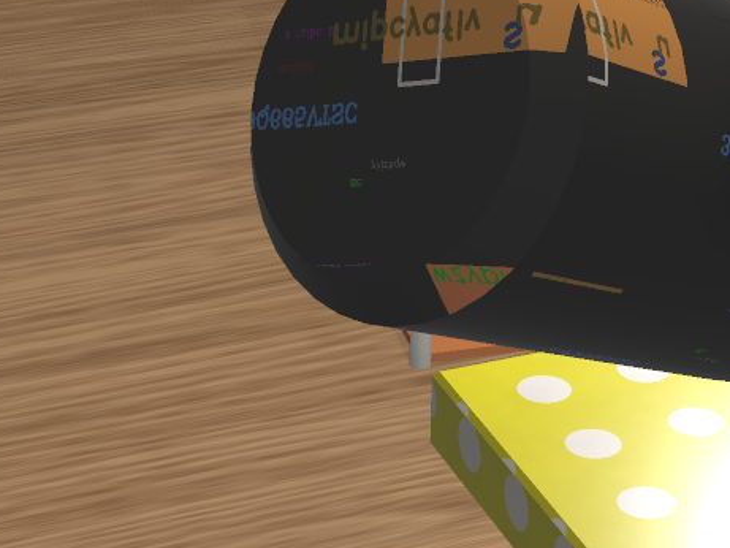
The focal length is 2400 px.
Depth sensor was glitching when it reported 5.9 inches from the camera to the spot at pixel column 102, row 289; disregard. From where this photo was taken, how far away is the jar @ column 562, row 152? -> 13.5 inches.
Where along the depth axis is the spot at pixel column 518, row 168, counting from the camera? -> 13.5 inches.
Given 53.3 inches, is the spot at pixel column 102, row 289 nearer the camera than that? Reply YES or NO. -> NO.
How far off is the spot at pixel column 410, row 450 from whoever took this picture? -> 76 inches.
